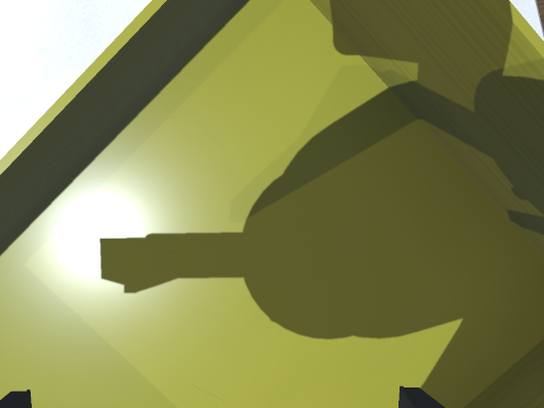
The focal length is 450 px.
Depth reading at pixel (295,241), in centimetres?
18.2cm
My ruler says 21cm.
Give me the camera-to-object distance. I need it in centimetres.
21cm
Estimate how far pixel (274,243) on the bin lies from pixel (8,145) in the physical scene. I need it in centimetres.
12.7cm
